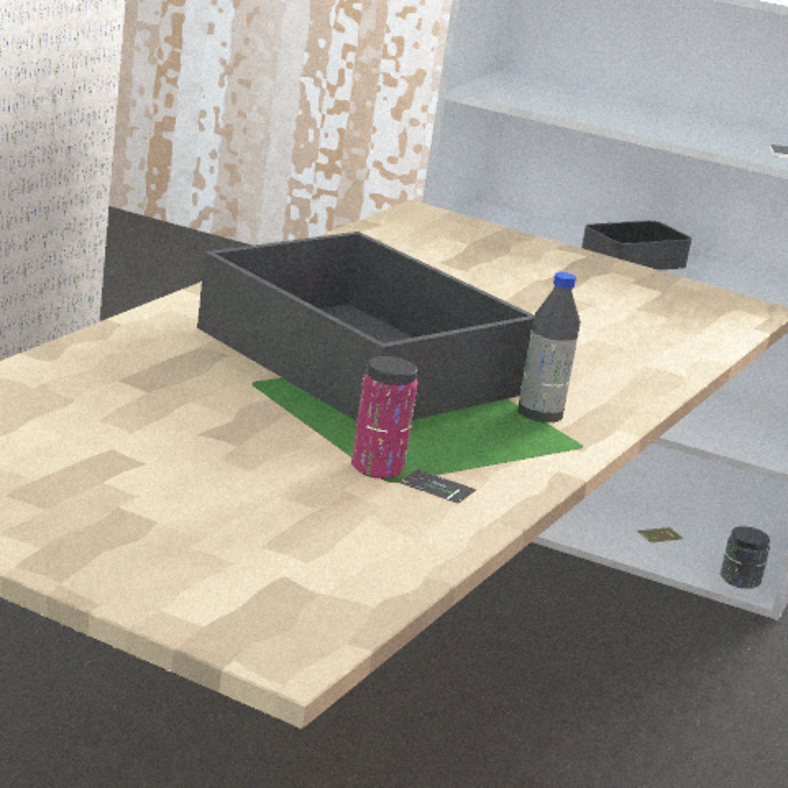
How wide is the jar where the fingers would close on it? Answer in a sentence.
The physical width of the jar comes out to 0.07 m.
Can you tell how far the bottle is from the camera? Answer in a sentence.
In camera coordinates, the bottle has a depth of 2.52 m.
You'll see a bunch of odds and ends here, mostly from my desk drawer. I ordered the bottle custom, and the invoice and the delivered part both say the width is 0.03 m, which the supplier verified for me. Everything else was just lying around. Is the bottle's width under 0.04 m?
Yes.
